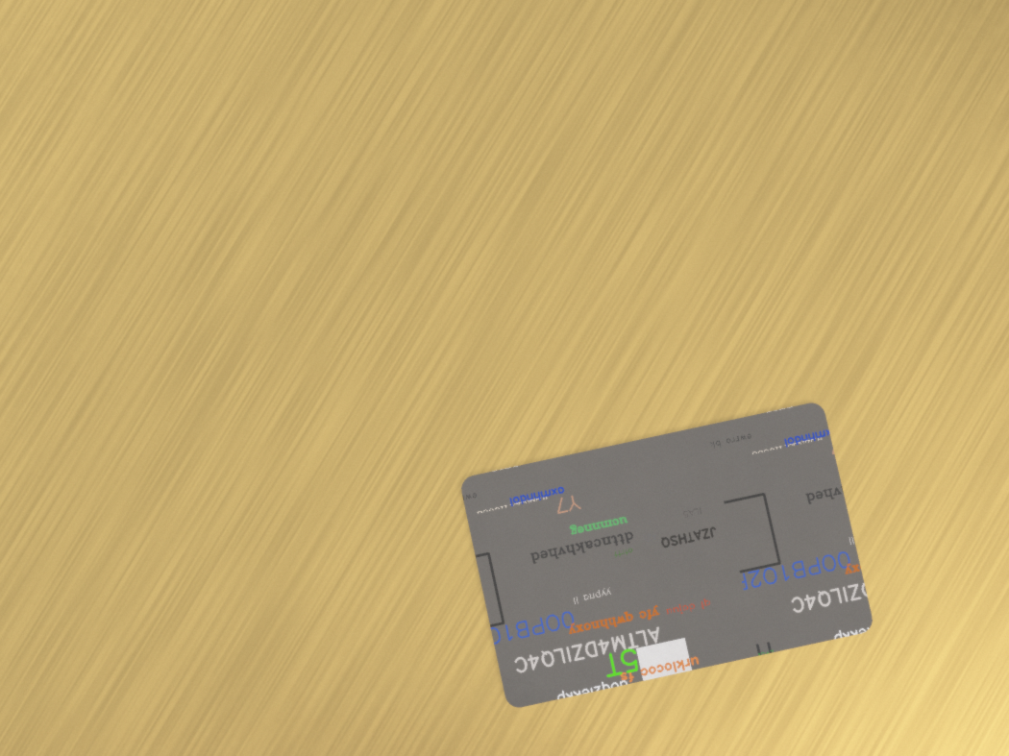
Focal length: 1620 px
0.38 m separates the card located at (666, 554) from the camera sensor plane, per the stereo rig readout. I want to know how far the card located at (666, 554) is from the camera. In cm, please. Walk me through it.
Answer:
Depth ≈ 38.0 cm (from the question)
Answer: 38.0 cm
